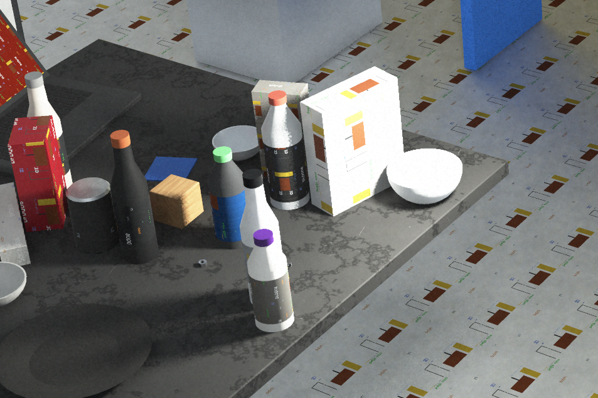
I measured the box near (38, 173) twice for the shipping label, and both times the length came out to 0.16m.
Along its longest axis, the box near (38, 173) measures 0.16m.
